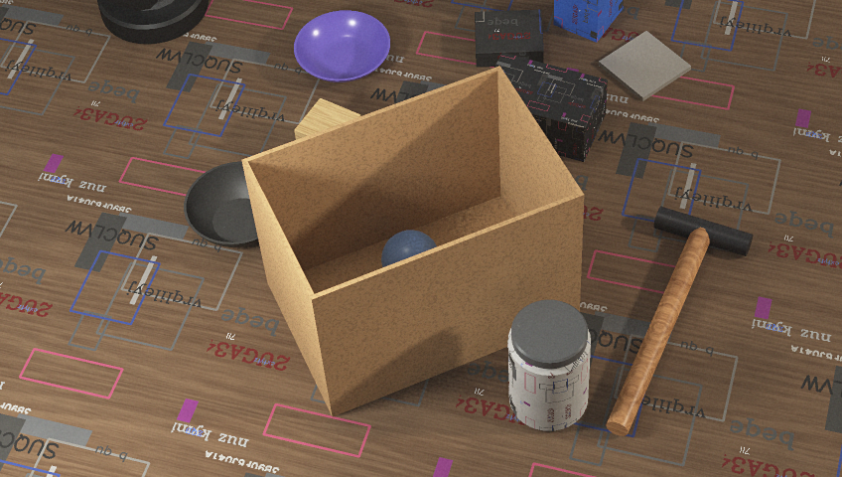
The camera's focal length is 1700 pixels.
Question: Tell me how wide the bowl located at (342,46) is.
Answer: 12 centimeters

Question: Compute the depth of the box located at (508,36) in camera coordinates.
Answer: 214 centimeters

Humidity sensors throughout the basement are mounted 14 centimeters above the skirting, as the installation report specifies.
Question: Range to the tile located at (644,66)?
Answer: 212 centimeters

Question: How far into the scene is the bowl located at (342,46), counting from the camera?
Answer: 218 centimeters

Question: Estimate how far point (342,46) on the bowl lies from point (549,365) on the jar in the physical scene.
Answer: 64 centimeters

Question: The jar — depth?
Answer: 172 centimeters

